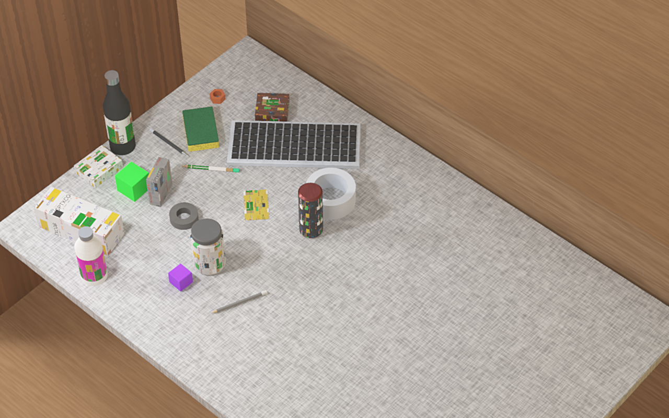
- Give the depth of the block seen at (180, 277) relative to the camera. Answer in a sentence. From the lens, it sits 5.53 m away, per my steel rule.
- Measured from the camera, the block seen at (180, 277) is 5.53 m away.
